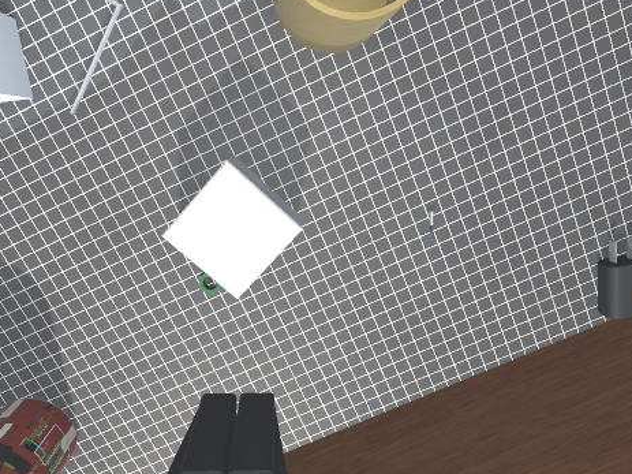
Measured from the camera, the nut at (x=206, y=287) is 35 centimetres away.
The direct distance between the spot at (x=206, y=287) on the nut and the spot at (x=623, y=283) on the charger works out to 29 centimetres.
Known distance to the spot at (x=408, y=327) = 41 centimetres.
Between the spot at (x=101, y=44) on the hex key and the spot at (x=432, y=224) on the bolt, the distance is 27 centimetres.
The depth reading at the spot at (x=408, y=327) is 41 centimetres.
